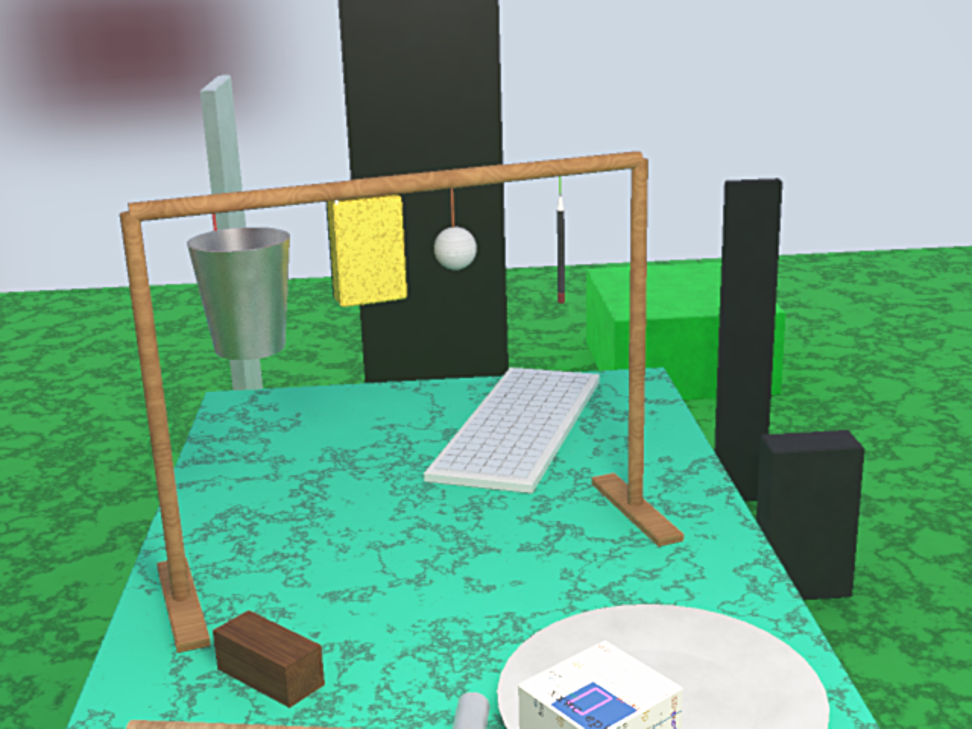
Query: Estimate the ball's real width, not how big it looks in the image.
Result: 38 mm
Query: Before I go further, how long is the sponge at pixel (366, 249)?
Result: 98 mm
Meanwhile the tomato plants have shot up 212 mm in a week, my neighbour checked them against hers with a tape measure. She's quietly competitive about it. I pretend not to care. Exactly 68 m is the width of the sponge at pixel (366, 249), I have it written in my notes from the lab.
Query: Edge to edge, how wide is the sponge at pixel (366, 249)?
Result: 68 m can't be right. It looks like about 68 mm.
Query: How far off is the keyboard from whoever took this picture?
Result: 1487 mm
